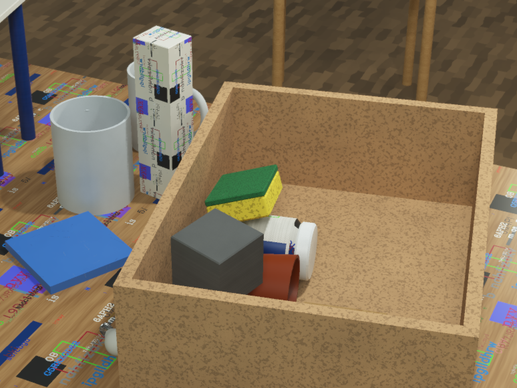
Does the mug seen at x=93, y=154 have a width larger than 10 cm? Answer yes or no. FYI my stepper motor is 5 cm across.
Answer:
no
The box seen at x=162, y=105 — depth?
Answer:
122 cm
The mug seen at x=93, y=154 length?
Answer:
14 cm
